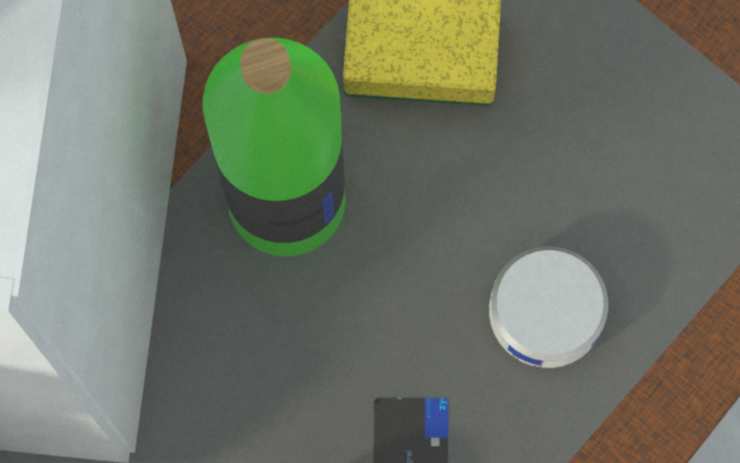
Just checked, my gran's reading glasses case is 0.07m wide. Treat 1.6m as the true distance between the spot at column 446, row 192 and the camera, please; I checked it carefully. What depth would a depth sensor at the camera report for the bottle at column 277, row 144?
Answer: Approximately 1.34m.
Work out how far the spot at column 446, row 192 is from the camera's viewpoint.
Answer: 1.6m.
